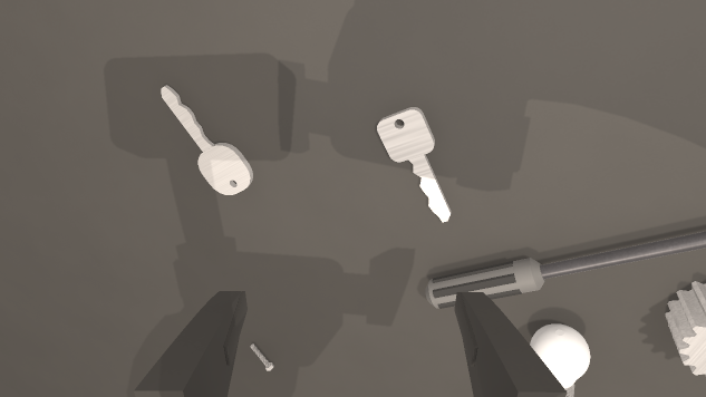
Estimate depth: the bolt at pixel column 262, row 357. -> roughly 28.8 centimetres
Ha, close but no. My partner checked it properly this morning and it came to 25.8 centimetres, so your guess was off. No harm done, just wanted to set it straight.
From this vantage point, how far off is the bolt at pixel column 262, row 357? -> 25.8 centimetres
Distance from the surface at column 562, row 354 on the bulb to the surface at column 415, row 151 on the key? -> roughly 9.6 centimetres
